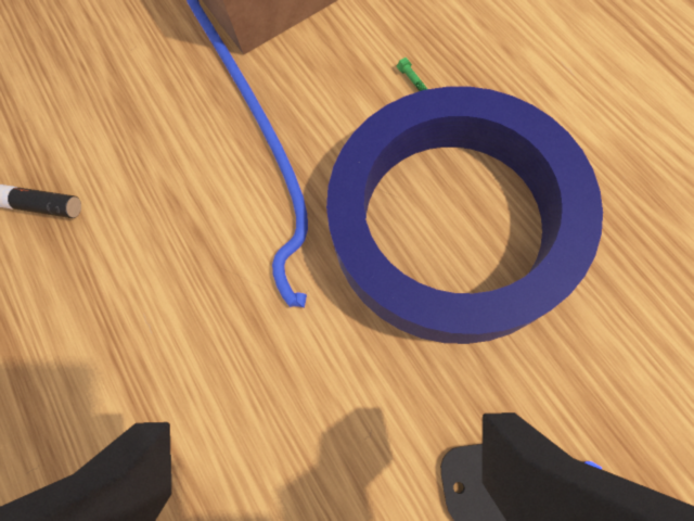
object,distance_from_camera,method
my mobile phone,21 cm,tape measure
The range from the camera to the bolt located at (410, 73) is 23 cm.
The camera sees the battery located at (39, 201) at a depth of 21 cm.
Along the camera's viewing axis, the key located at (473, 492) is 17 cm out.
